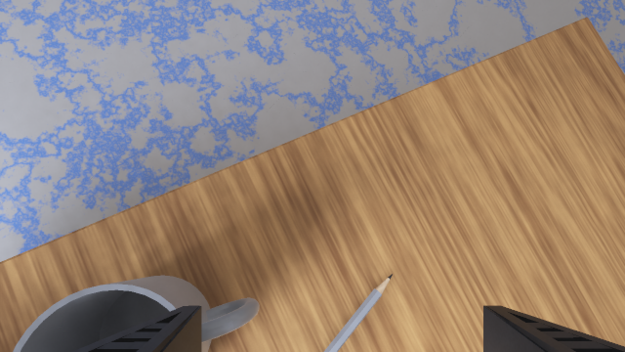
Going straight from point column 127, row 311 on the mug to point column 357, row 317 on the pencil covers 184 millimetres.
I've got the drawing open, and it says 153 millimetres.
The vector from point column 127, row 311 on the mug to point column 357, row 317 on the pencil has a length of 153 millimetres.
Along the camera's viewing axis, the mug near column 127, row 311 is 230 millimetres out.
